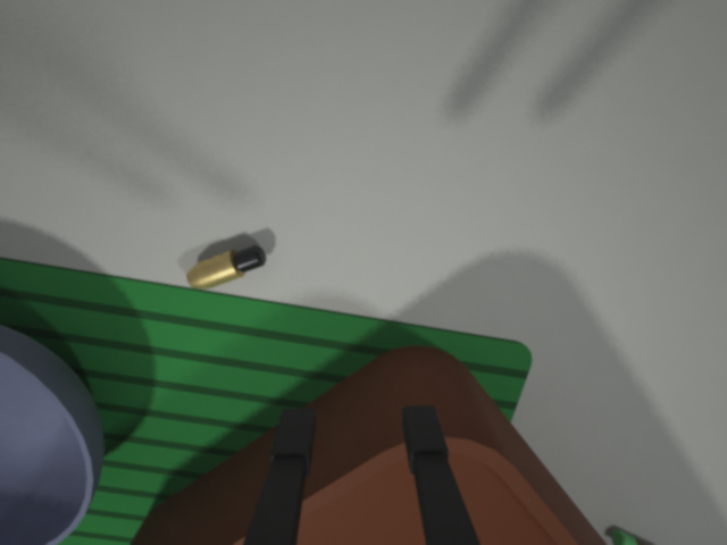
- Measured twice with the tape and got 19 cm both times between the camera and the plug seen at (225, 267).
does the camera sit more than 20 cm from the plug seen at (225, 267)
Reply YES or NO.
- NO
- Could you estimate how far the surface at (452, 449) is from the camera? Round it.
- 15 cm
